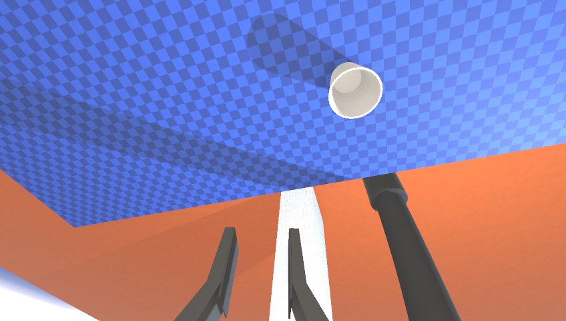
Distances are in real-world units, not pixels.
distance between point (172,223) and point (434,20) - 96 inches
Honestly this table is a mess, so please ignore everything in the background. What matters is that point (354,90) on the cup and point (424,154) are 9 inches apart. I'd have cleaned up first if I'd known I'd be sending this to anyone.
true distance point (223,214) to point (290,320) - 47 inches
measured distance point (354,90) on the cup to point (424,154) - 9 inches
